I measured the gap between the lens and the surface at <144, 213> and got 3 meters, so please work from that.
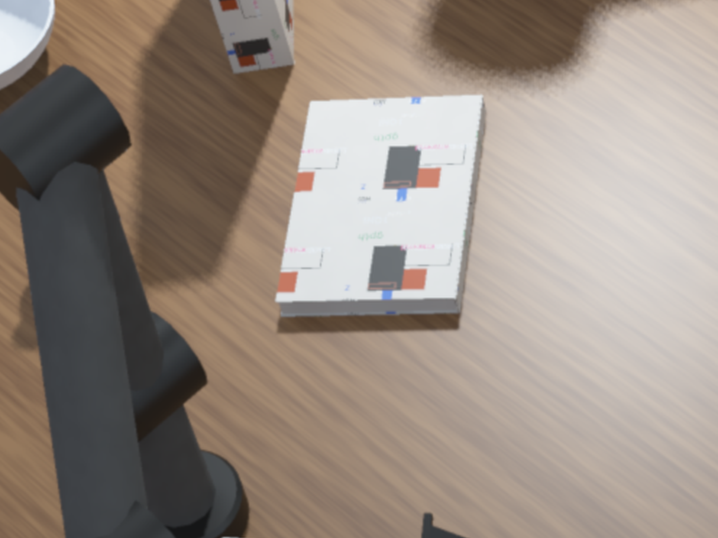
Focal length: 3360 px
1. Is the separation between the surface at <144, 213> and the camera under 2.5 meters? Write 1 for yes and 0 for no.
0
